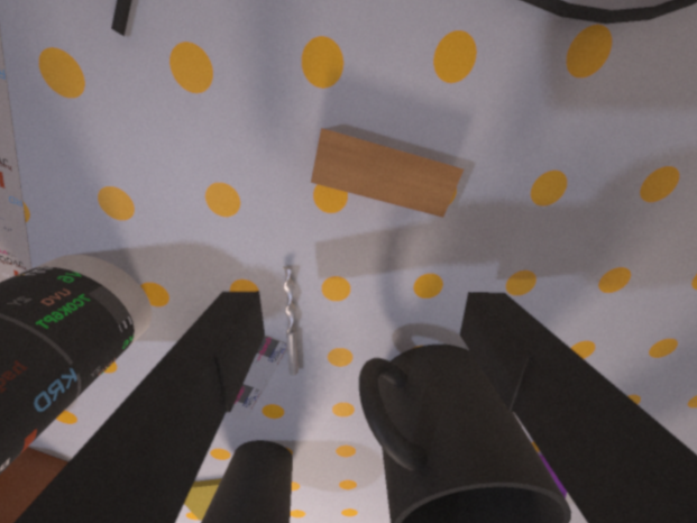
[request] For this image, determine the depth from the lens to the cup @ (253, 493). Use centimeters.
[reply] 18 centimetres
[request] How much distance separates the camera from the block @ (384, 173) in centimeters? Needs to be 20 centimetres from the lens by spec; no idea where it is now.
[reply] 11.5 centimetres
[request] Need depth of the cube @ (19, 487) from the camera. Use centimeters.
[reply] 20.1 centimetres
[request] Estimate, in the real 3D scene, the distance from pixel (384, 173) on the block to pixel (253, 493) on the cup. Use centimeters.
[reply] 22.3 centimetres
